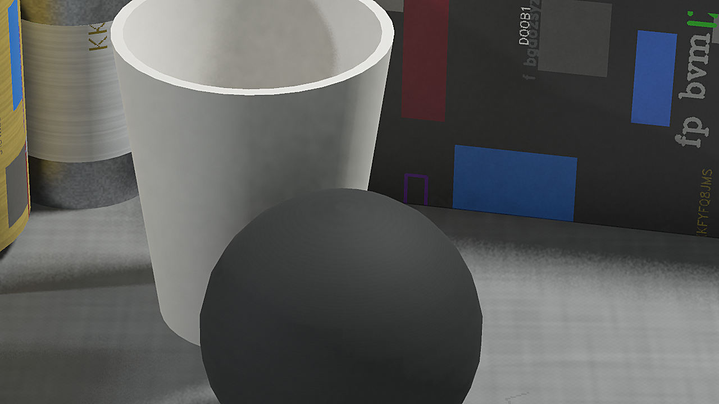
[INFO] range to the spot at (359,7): 0.675m
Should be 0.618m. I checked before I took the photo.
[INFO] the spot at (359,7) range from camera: 0.618m
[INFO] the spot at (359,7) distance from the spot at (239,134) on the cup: 0.054m
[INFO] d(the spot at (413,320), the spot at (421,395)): 0.016m
